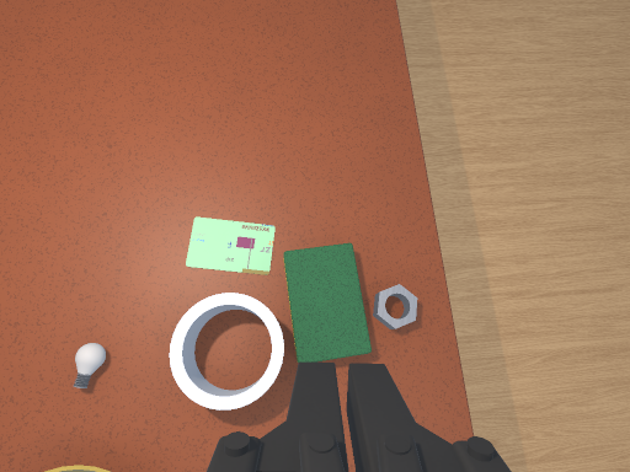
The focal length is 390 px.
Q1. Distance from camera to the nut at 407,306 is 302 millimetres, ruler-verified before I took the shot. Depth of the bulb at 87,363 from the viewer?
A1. about 268 millimetres

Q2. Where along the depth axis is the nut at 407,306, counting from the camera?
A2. 302 millimetres

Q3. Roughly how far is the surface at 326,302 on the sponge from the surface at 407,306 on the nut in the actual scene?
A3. about 65 millimetres

